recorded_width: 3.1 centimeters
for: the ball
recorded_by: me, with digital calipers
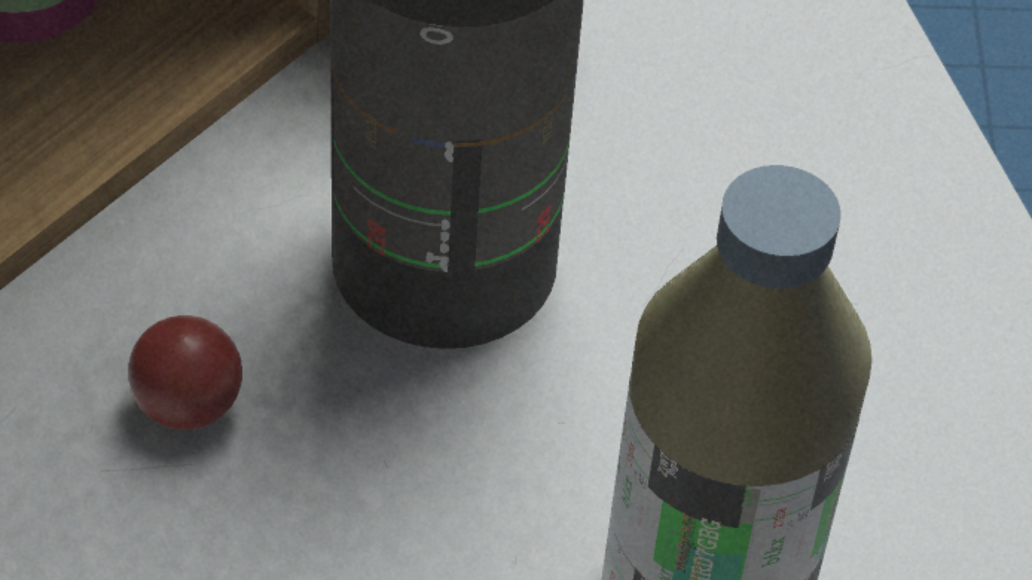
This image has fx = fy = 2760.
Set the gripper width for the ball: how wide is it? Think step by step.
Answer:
Actual size = 3.1 cm (given)
Answer: 3.1 cm
